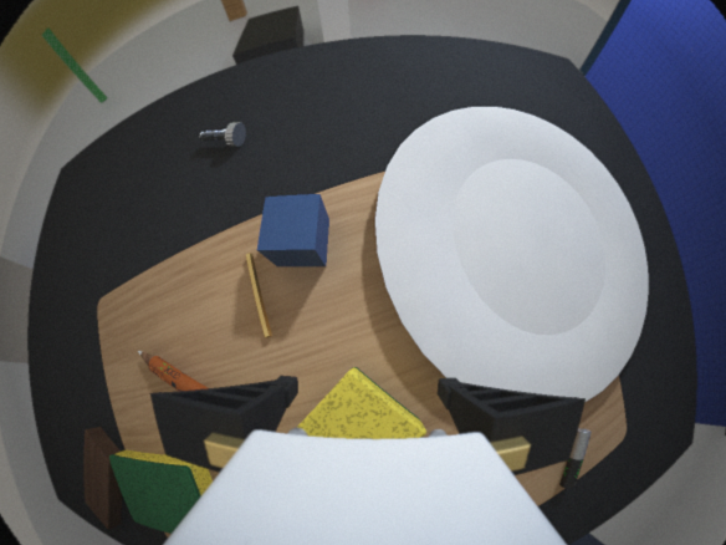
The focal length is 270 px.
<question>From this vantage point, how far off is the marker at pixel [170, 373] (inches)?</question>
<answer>6 inches, roughly.</answer>
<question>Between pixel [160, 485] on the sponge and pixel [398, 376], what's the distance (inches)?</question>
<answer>Roughly 8 inches in a straight line.</answer>
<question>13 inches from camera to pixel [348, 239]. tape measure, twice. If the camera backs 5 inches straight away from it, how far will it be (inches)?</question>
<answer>That comes to 18 inches.</answer>
